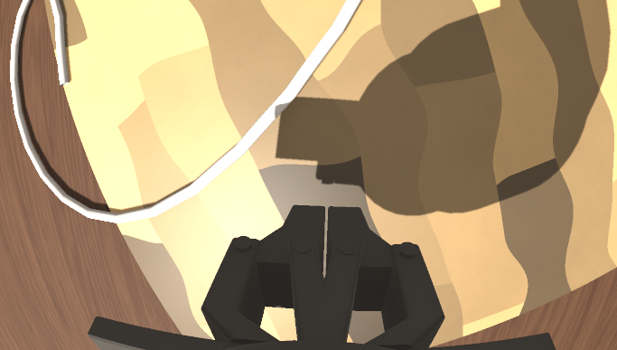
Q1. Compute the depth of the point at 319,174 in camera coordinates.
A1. It's about 0.131 m away.

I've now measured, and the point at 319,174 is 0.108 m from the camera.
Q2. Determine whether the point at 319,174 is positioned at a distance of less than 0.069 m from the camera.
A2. Nope.

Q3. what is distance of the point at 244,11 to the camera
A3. That's 0.097 m.

